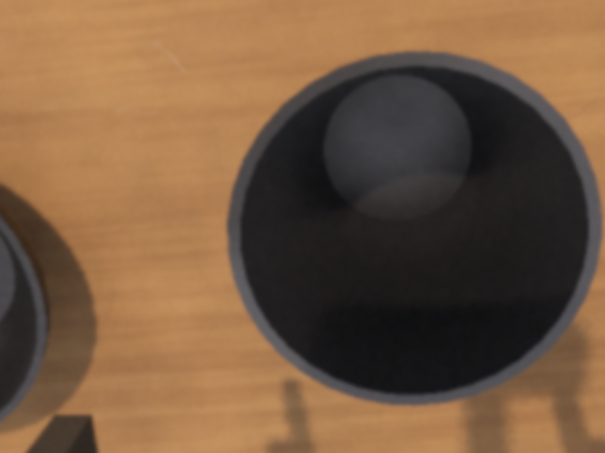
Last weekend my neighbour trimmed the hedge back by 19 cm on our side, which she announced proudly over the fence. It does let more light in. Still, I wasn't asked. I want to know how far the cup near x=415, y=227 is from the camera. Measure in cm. 25.9 cm.
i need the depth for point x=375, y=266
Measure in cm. 23.2 cm.
